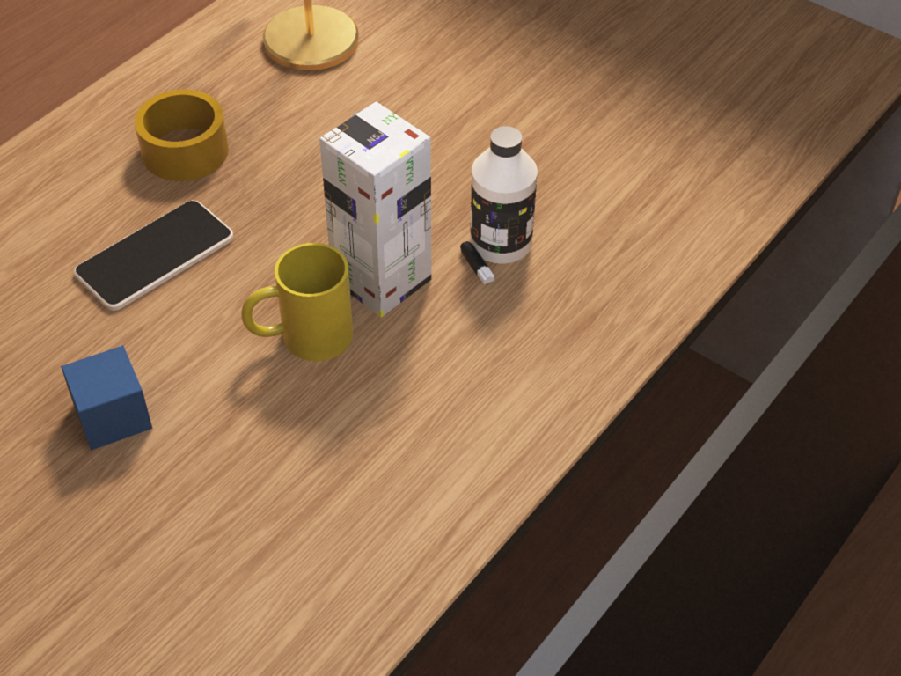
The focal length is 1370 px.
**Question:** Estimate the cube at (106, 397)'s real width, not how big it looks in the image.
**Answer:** 6 centimeters

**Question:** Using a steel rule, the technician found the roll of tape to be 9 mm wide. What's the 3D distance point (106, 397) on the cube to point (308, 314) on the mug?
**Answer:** 19 centimeters

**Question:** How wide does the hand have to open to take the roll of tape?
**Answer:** I think there's been a mix-up: it looks like 9 centimeters, not 9 mm.

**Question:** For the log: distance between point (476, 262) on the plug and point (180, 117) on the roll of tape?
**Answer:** 39 centimeters

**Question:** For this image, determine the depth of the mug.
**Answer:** 126 centimeters

